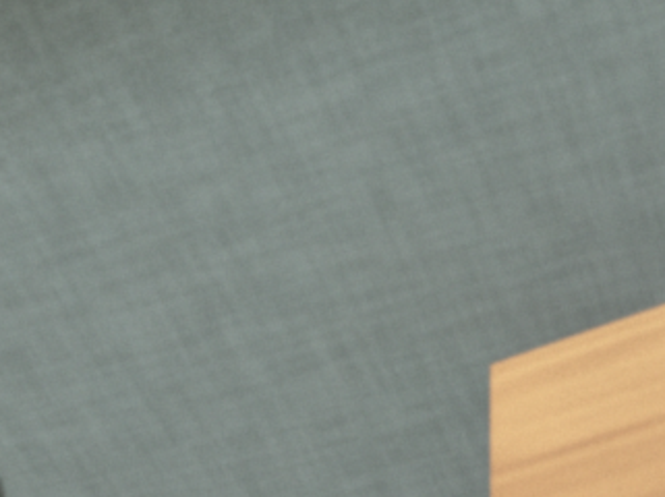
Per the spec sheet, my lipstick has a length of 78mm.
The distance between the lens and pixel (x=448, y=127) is 145mm.
